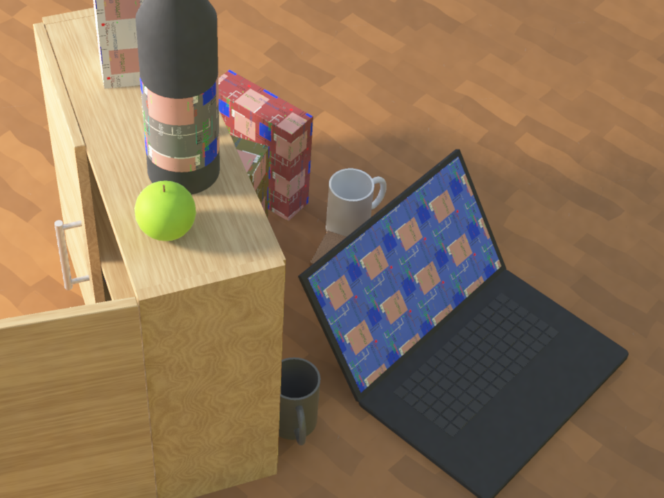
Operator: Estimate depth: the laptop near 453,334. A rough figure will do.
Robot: About 7 ft.
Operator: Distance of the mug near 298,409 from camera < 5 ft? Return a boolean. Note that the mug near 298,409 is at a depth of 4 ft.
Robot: True
